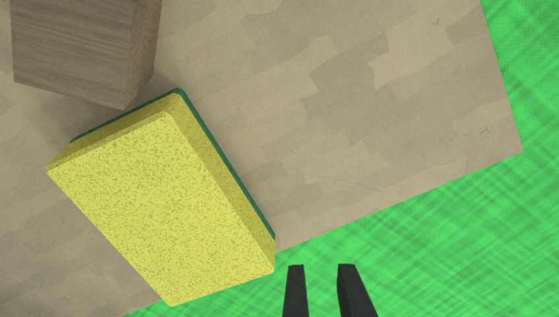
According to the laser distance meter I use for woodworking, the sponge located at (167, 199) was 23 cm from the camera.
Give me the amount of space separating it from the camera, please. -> The depth is 23 cm.
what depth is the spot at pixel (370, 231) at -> 29.3 cm.
